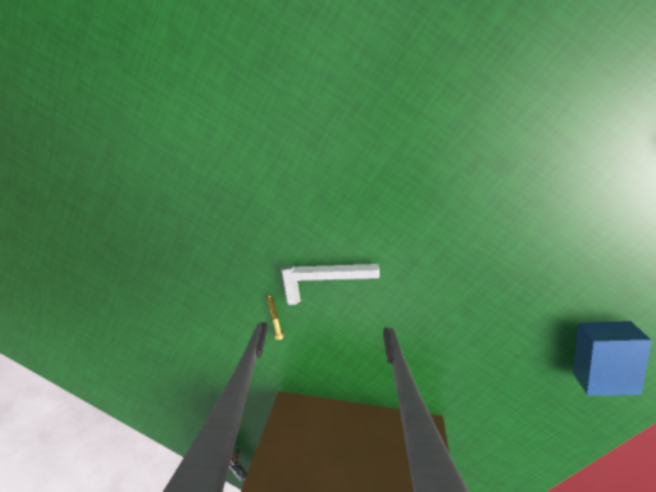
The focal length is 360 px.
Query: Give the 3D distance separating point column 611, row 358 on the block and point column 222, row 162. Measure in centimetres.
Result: Estimated: 24.6 cm.
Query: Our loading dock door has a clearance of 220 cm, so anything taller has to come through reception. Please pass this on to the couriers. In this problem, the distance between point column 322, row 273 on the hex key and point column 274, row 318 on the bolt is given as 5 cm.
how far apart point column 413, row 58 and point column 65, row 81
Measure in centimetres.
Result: It comes to 19.4 cm.
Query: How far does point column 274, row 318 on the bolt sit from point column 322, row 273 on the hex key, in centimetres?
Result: Straight line: 5 cm.
